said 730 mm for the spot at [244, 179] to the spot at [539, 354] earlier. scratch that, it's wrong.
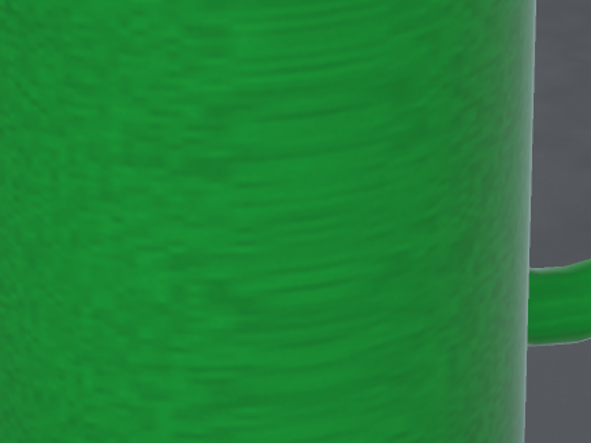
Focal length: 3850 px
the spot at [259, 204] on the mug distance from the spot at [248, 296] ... 11 mm
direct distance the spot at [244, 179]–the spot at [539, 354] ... 118 mm
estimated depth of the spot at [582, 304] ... 485 mm
